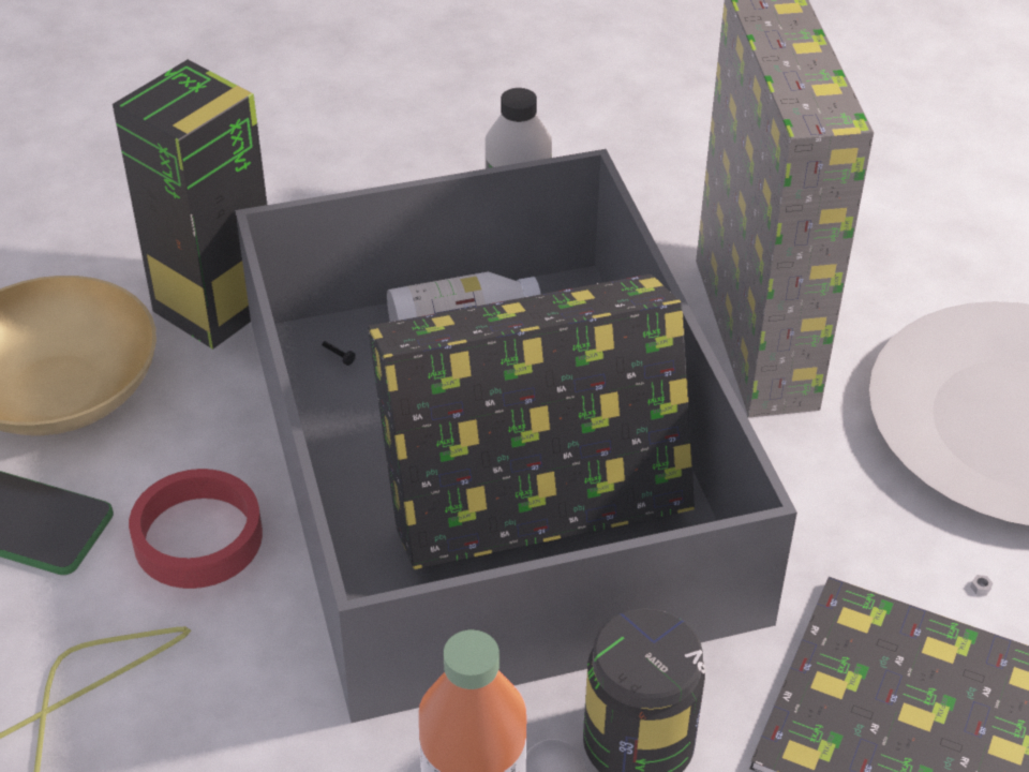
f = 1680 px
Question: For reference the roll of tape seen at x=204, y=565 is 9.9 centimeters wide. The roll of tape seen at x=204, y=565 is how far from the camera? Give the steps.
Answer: Actual size ≈ 9.9 cm (from the question)
Endpoints: (132, 544), (260, 512)
Size in pixels = sqrt((260 - 132)^2 + (544 - 512)^2) = 132 px
Distance = focal length * actual size / size in pixels = 1680 * 9.9 / 132 = 126.0 cm
